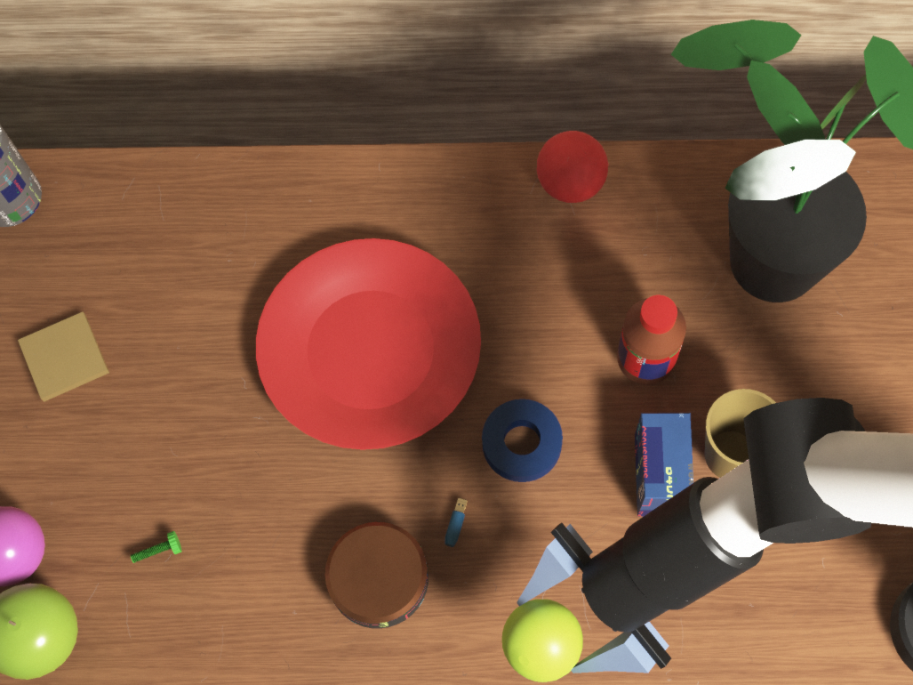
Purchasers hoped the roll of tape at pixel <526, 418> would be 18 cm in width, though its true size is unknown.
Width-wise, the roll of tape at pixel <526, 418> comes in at 7 cm.
